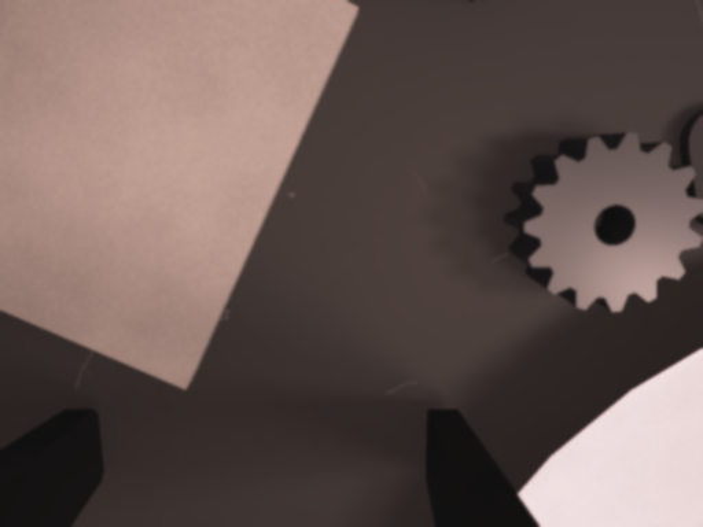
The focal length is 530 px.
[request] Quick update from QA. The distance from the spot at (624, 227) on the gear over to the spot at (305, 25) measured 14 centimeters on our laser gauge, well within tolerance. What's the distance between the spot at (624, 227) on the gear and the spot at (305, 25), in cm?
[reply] 14
